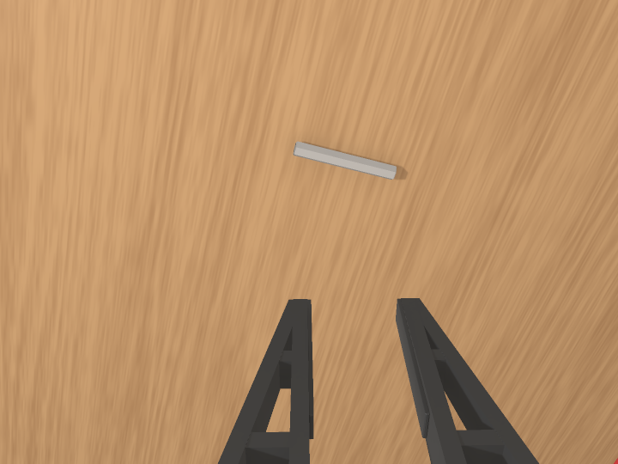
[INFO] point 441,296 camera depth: 10.4 inches.
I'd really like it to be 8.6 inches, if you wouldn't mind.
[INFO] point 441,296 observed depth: 10.4 inches.
